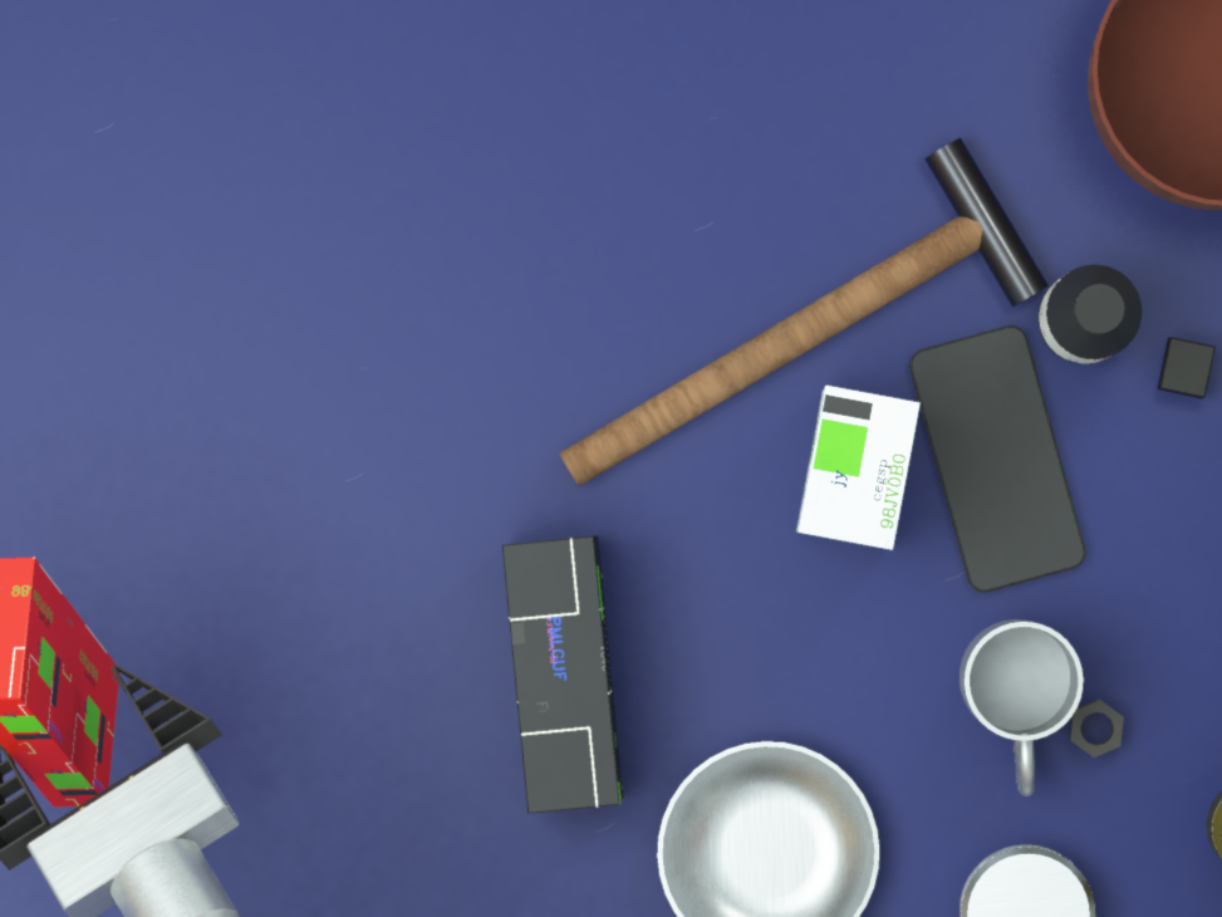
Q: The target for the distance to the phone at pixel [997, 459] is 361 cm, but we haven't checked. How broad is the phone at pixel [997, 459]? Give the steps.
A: Distance from the camera ≈ 353.2 cm
Endpoints: (940, 474), (1055, 443)
Span in pixels = √((1055 - 940)² + (474 - 443)²) = 119 px
Focal length ≈ 5540 px
Actual span = distance from the camera × span in pixels / focal length = 353.2 × 119 / 5540 = 7.6 cm
